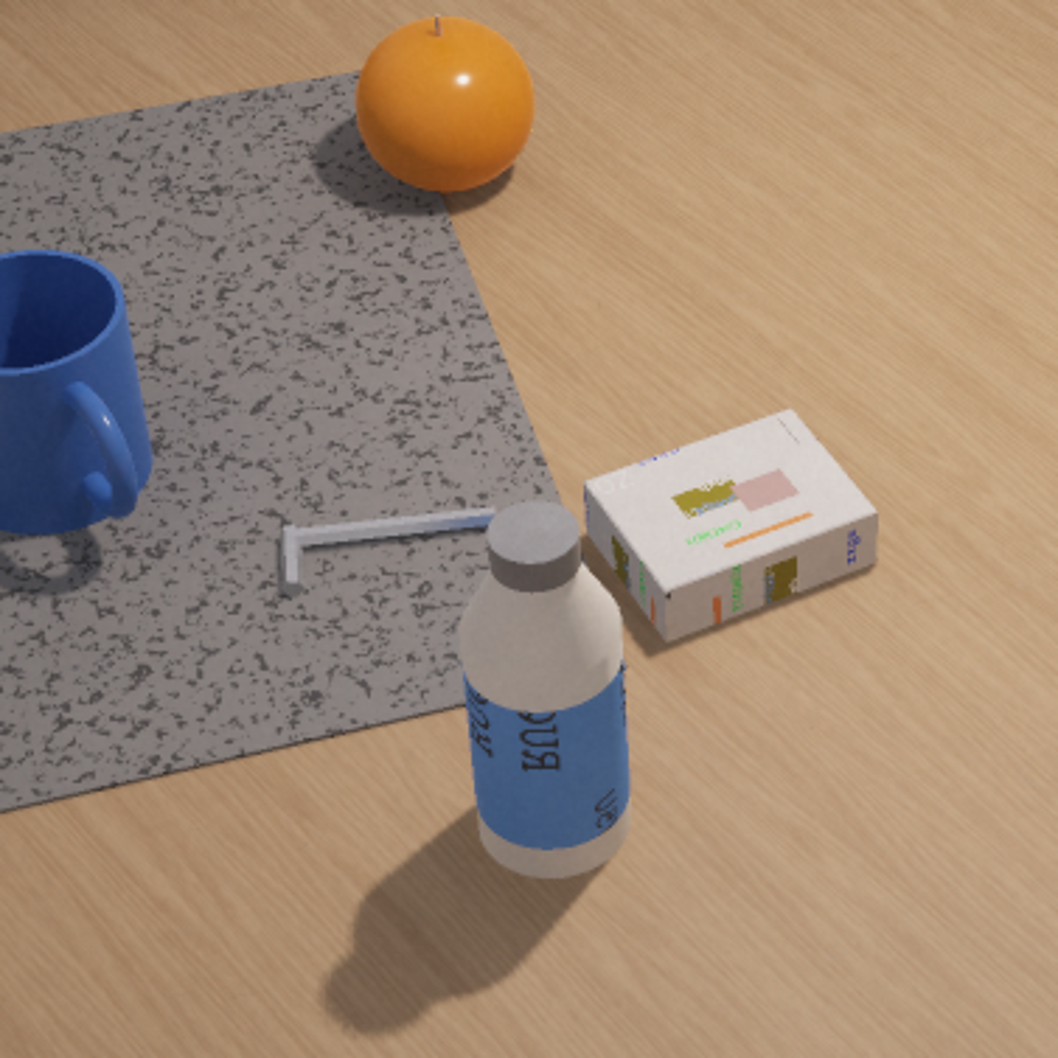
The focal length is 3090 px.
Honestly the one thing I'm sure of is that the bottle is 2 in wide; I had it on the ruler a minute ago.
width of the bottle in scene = 2 in
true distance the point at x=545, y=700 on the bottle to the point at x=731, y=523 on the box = 7 in
